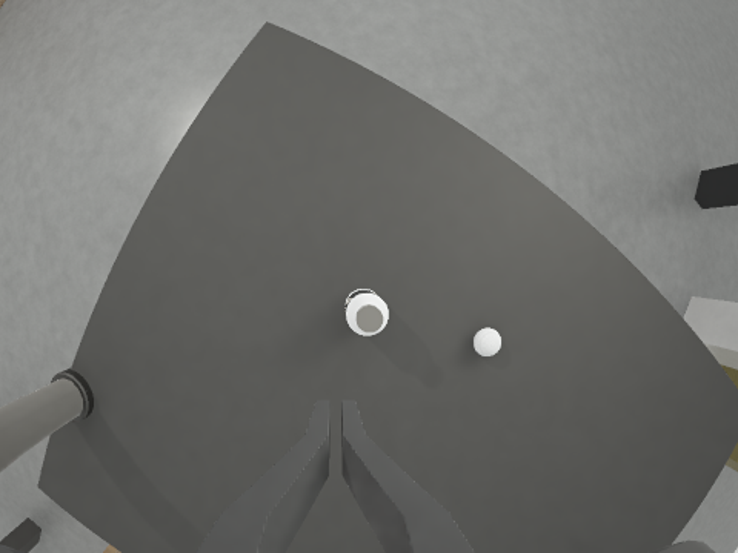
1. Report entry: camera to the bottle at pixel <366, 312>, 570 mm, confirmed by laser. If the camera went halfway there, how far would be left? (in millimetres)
That comes to 285 millimeters.
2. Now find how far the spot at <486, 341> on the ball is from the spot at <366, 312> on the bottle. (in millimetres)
The direct distance between the spot at <366, 312> on the bottle and the spot at <486, 341> on the ball works out to 263 millimeters.
